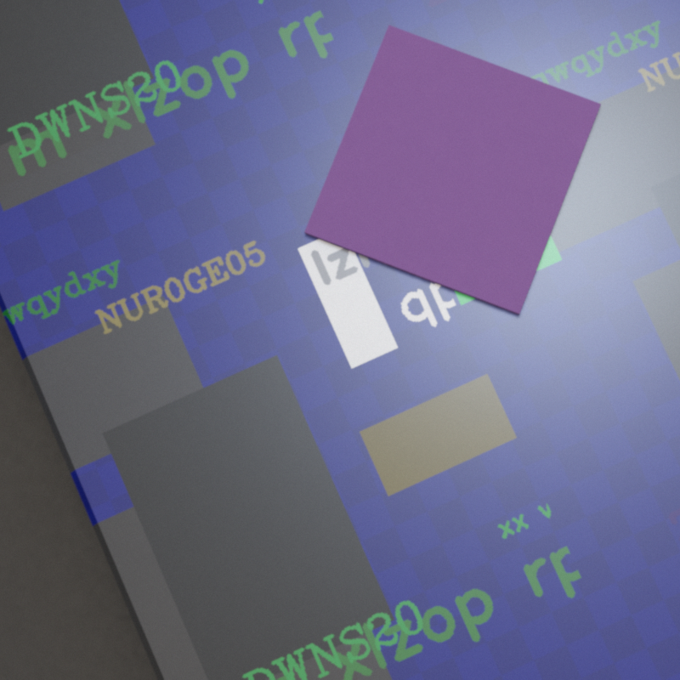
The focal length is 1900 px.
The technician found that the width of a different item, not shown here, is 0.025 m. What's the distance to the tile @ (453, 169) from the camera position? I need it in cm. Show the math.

Actual span ≈ 6.4 cm
Edge pixels: (347, 128), (559, 209)
Span in the image = √((559 - 347)² + (209 - 128)²) = 227 px
Distance = focal length · actual span / span in the image = 1900 · 6.4 / 227 = 53.6 cm
